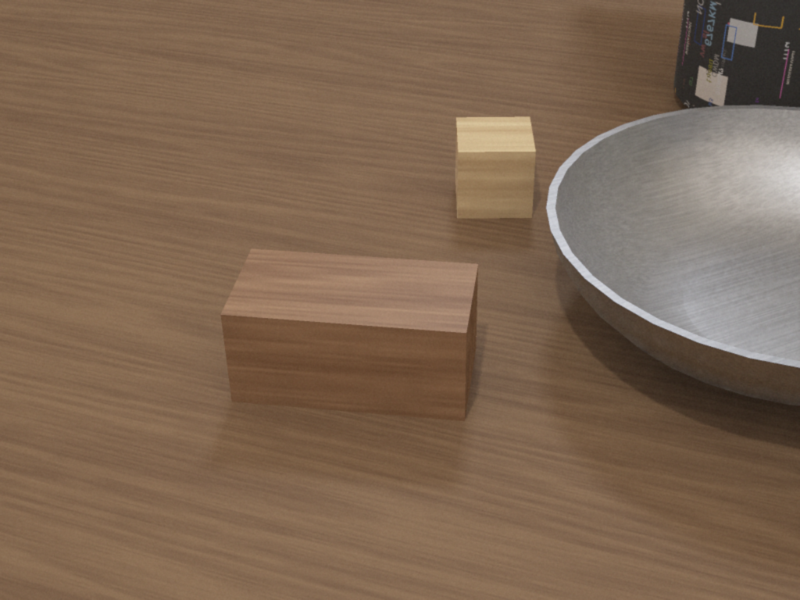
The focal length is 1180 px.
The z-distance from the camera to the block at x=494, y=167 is 47 centimeters.
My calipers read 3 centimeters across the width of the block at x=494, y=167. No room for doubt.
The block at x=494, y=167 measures 3 centimeters across.
